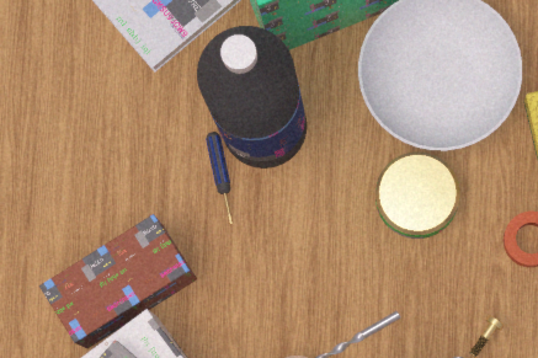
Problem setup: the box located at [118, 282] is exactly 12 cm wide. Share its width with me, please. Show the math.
Physical span = 12.0 cm (given)
Answer: 12.0 cm
